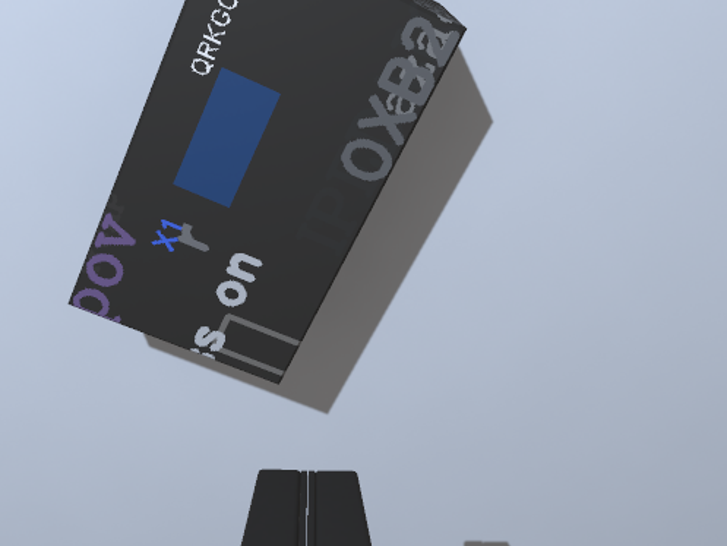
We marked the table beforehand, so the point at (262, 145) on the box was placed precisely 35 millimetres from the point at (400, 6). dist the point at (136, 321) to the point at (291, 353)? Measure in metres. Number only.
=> 0.033
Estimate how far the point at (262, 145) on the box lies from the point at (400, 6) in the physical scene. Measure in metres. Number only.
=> 0.035
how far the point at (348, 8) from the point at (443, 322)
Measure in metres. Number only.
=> 0.091
